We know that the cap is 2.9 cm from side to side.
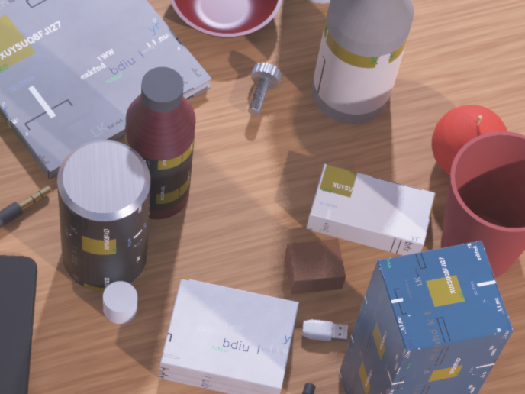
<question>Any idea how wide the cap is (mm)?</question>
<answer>29 mm</answer>
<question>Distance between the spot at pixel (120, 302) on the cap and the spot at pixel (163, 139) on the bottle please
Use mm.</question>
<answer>approximately 150 mm</answer>
